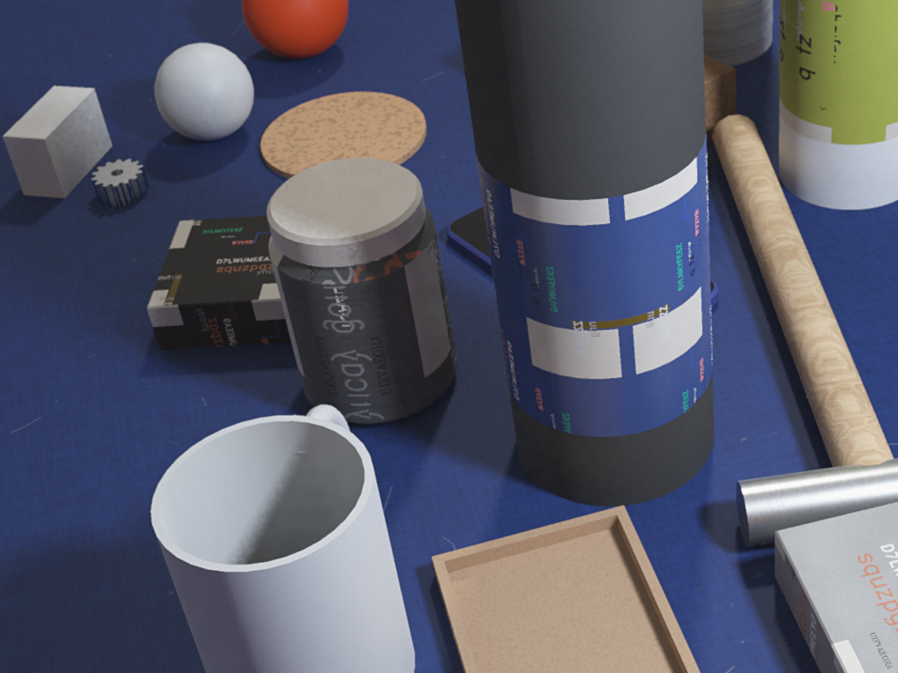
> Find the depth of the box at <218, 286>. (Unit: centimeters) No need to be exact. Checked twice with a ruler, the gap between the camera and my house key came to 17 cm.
73 cm.
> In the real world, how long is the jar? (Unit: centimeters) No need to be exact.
12 cm.
